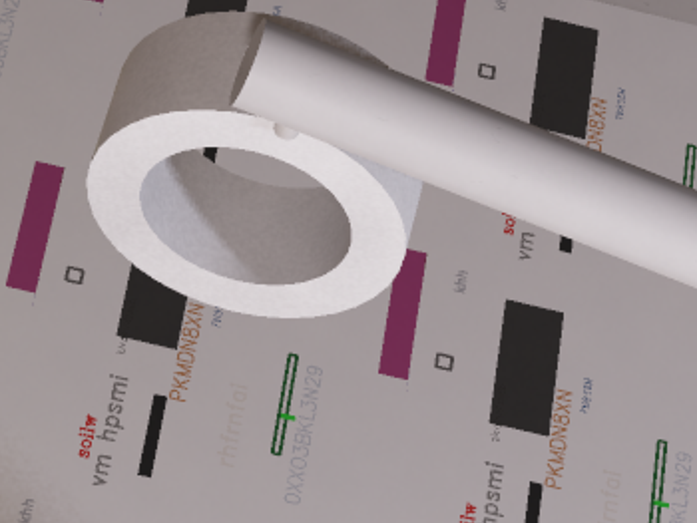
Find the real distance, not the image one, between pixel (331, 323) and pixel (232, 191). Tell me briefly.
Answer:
That's roughly 34.2 cm.
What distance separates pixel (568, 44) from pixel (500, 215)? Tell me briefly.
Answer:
They're about 6.3 cm apart.
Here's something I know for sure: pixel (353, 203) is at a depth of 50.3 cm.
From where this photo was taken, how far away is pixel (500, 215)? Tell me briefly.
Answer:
90.4 cm.
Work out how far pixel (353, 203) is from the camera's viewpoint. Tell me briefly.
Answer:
It's 50.3 cm.
